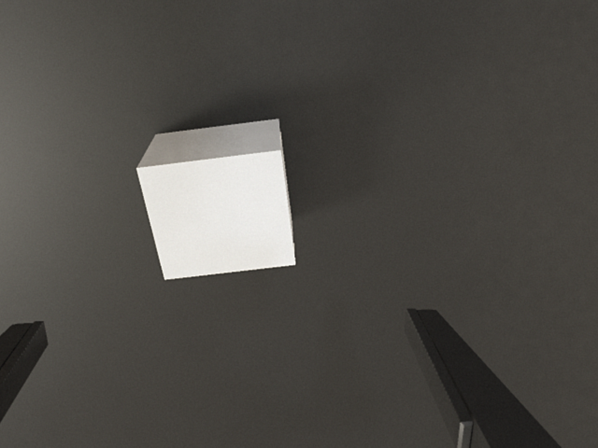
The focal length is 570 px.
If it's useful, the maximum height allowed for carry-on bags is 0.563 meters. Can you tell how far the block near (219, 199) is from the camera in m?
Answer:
Roughly 0.187 meters.
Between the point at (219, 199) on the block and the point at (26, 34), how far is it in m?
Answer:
It's about 0.089 meters.
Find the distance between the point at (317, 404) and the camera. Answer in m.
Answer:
0.277 meters, roughly.
